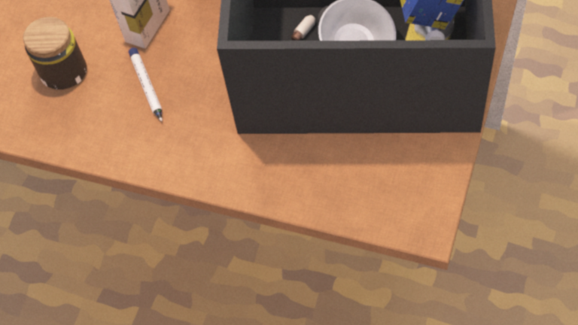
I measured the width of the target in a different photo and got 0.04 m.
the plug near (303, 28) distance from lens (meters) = 1.59
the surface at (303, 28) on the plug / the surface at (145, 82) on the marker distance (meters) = 0.27
